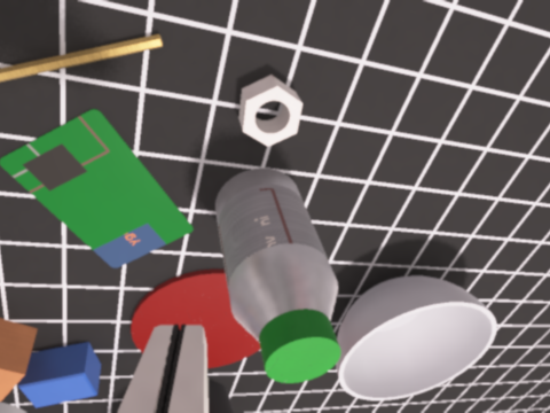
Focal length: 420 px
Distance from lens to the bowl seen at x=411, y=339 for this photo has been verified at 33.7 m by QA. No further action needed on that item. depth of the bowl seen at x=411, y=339 About 33.7 centimetres, going by the photo. Is 33.7 m a typo?
